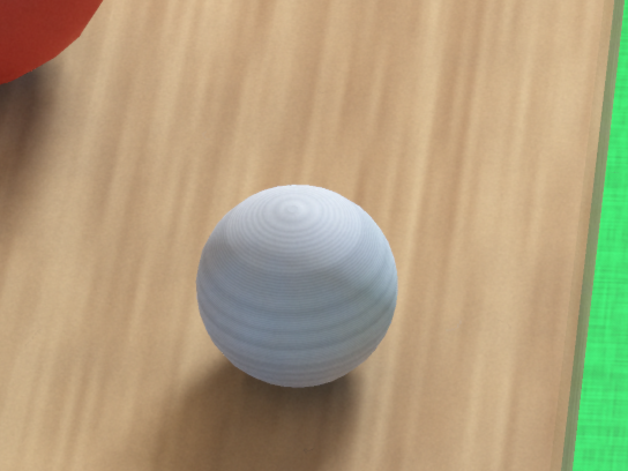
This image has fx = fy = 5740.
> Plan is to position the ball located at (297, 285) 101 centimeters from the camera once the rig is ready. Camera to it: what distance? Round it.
About 111 centimeters.
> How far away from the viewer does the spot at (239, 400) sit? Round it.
About 114 centimeters.
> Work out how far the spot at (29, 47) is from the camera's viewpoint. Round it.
About 119 centimeters.
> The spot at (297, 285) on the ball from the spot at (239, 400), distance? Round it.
About 4 centimeters.
